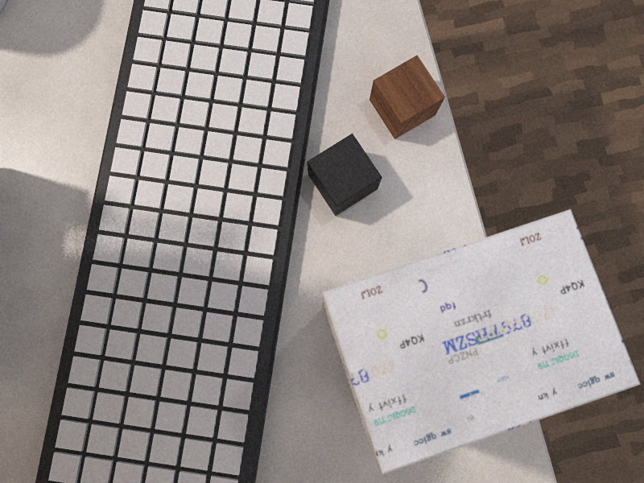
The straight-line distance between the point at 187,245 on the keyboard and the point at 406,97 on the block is 0.17 meters.
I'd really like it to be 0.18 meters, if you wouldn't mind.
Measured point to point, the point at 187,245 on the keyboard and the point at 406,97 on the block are 0.17 meters apart.
